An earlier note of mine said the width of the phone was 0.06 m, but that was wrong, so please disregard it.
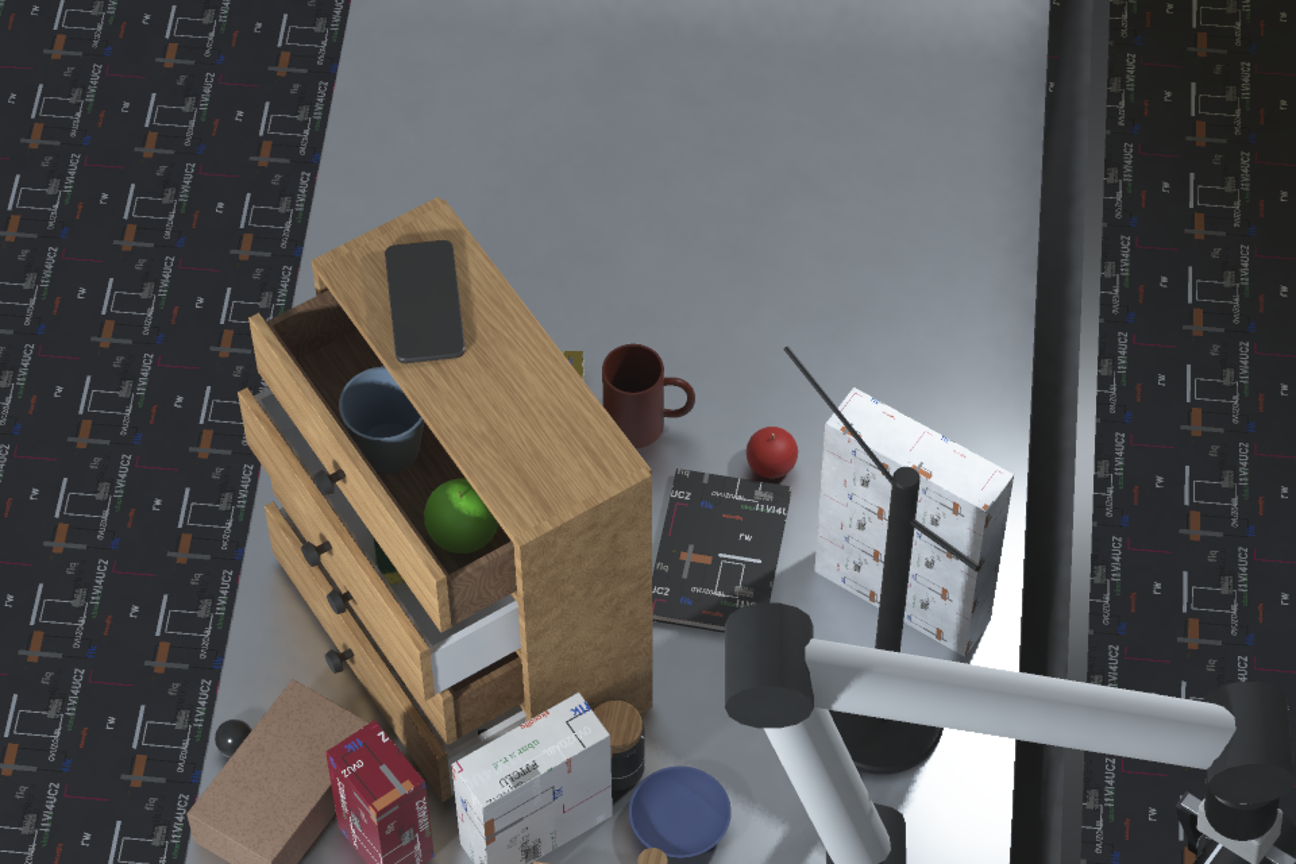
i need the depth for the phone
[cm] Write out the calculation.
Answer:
Physical span ≈ 7.1 cm
Opposite edges: (390, 305), (458, 297)
Span in the image = √((458 − 390)² + (305 − 297)²) = 68 px
Focal length ≈ 3430 px
Distance from the camera = focal length × physical span / span in the image = 3430 × 7.1 / 68 = 358.1 cm
